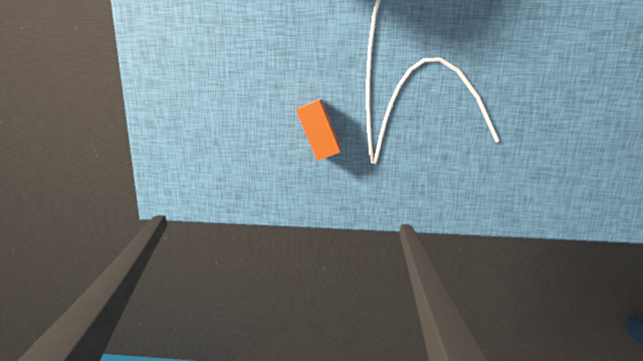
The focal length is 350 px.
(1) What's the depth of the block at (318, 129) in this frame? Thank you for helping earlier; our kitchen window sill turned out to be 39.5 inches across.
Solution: about 11.7 inches
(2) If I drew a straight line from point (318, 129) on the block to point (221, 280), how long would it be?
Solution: about 46.3 inches
